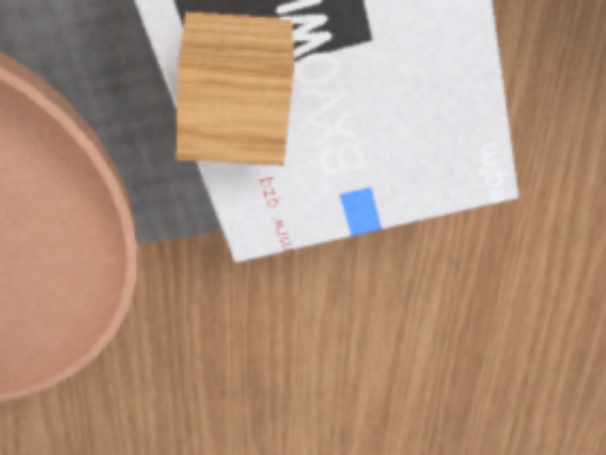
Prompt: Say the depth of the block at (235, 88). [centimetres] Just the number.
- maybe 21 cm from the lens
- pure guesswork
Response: 19

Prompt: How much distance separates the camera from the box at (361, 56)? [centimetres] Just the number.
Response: 21

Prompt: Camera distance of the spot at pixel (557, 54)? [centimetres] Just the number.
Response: 29

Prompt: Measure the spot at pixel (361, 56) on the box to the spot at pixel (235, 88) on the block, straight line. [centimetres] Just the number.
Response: 4

